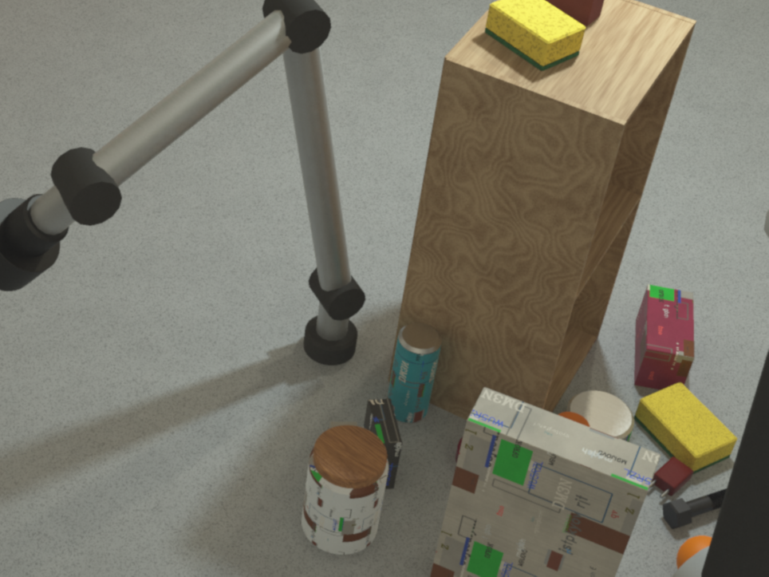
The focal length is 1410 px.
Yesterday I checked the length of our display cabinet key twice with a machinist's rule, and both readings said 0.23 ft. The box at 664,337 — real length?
0.5 ft
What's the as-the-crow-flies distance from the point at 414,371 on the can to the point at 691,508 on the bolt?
1.2 ft
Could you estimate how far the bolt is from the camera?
5.5 ft
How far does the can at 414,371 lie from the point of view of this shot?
5.6 ft
